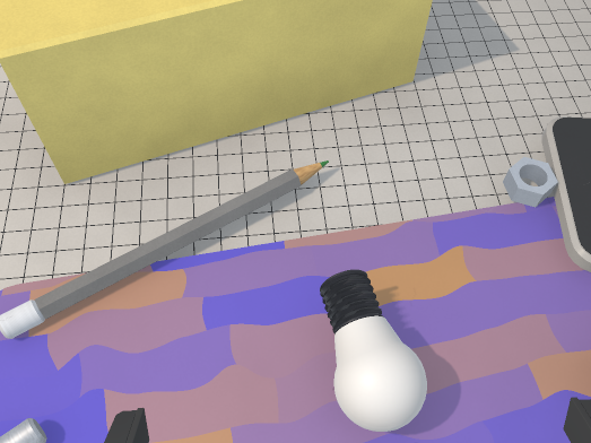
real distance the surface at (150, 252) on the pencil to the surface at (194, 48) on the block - 0.071 metres
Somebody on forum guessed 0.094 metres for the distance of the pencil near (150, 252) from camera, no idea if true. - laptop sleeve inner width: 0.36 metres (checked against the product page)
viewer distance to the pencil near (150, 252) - 0.202 metres
